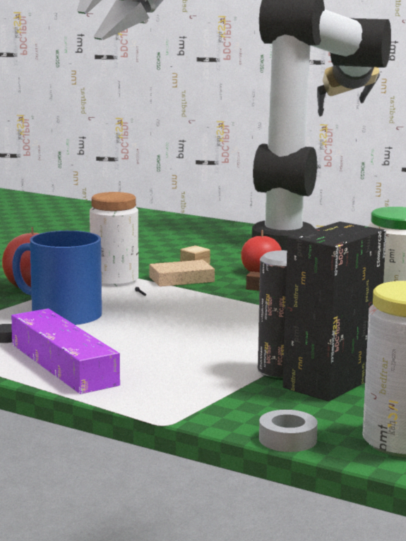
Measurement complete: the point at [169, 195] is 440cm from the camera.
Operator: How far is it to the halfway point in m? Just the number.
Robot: 2.2
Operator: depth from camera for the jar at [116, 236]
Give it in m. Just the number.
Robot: 1.69
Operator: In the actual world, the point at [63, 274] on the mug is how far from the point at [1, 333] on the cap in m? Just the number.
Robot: 0.122
